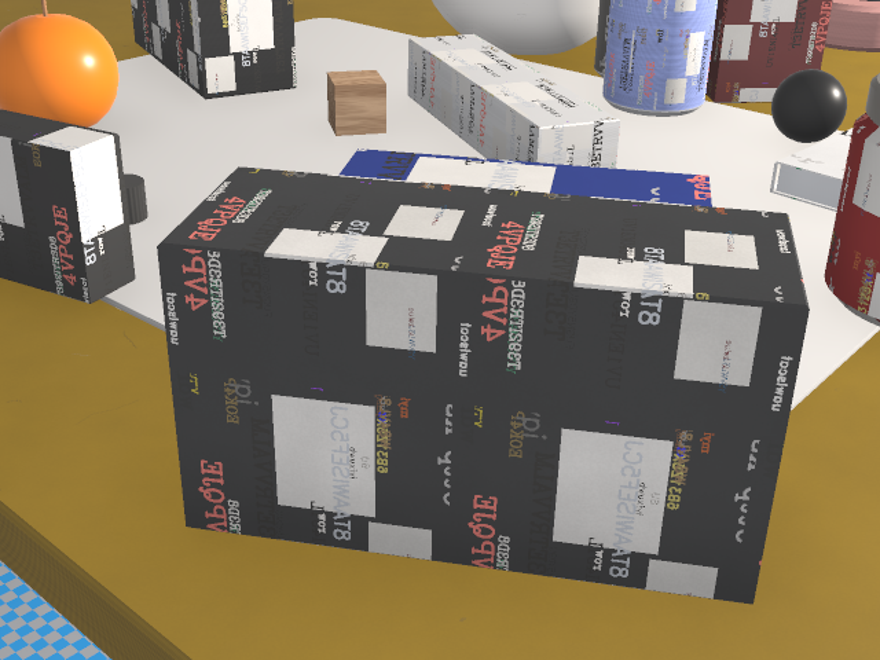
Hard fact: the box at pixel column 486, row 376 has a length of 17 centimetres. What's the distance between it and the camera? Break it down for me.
True size ≈ 17.0 cm (from the question)
Edges: (165, 326), (789, 411)
Apparent size = √((789 - 165)² + (411 - 326)²) = 630 px
Focal length ≈ 1140 px
Depth = focal length × true size / apparent size = 1140 × 17.0 / 630 = 30.8 cm
